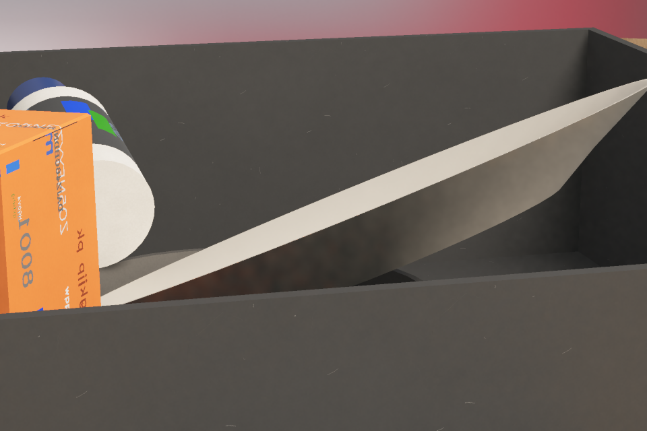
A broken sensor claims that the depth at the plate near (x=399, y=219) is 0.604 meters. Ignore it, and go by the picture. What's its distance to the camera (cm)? ~64 cm.
